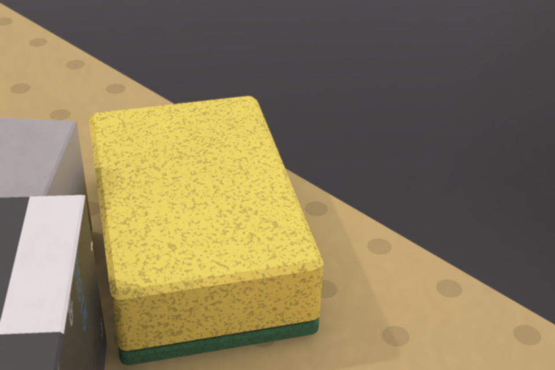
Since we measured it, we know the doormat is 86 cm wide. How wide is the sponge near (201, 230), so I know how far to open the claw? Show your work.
Depth ≈ 28.5 cm
Edge pixels: (104, 240), (304, 215)
Apparent size = √((304 - 104)² + (240 - 215)²) = 202 px
Focal length ≈ 860 px
Actual size = depth × apparent size / focal length = 28.5 × 202 / 860 = 6.7 cm
